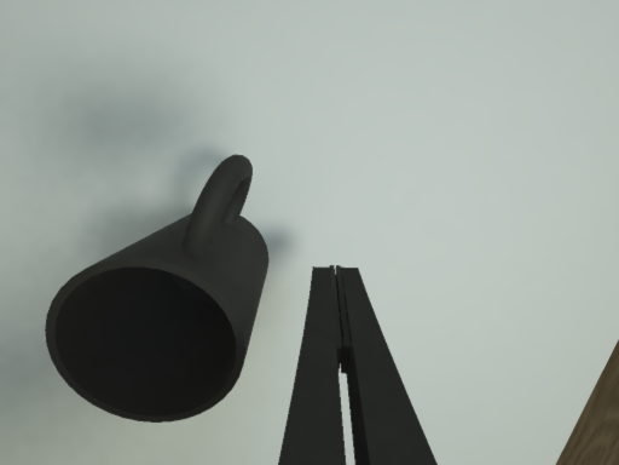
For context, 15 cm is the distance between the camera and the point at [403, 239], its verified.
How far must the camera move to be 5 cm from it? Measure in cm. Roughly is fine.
10 cm
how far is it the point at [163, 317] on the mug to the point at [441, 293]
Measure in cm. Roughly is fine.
about 15 cm
